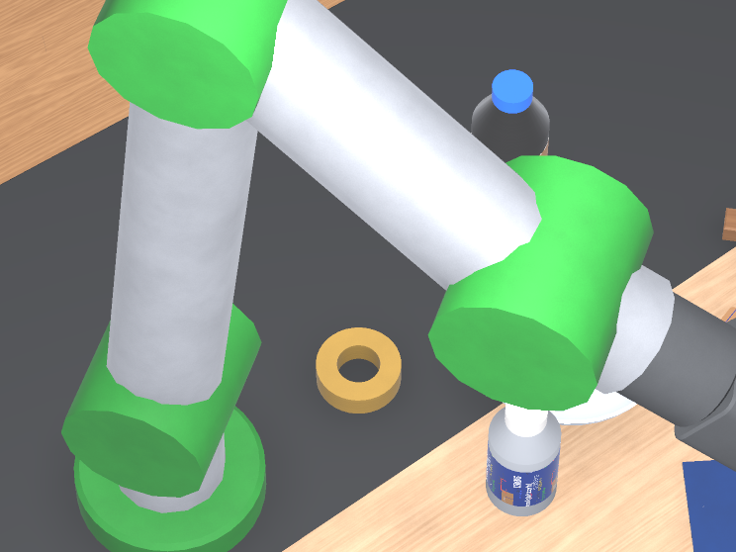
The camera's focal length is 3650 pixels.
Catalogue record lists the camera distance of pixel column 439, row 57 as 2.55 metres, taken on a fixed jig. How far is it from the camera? 2.55 metres.
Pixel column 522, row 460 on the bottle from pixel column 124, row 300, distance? Approx. 0.31 metres.
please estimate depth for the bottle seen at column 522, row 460 Approx. 2.29 metres.
